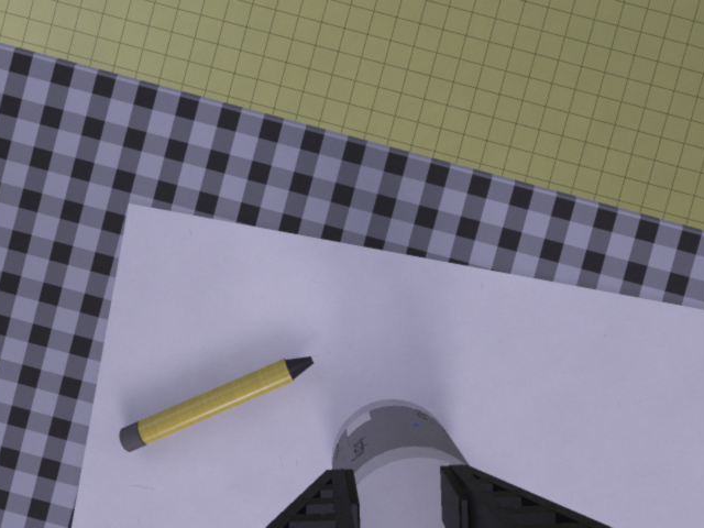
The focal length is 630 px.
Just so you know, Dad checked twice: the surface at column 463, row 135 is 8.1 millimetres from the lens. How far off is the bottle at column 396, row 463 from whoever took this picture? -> 257 millimetres
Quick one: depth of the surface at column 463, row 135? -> Roughly 1128 millimetres. The 8.1 millimetres figure must have the wrong number or unit.
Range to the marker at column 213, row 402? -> 339 millimetres
